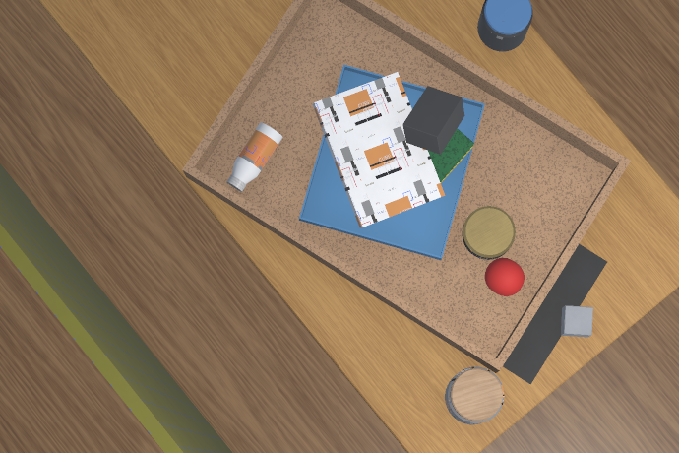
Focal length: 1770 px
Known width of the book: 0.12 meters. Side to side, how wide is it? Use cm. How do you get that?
Actual span = 12.0 cm (given)
No estimate is needed, so the answer is 12.0 cm.
